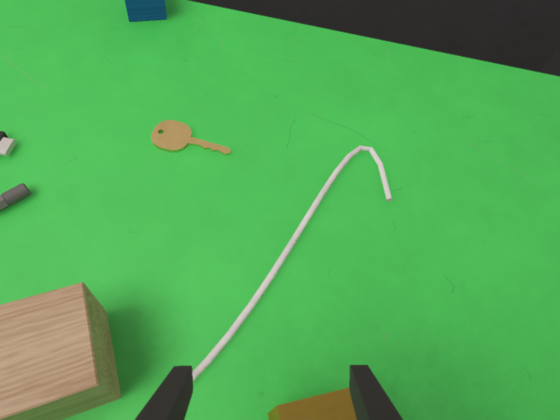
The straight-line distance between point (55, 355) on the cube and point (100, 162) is 14.2 cm.
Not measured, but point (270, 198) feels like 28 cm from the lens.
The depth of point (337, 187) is 28.5 cm.
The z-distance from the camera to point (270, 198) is 27.3 cm.
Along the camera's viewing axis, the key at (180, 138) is 28.6 cm out.
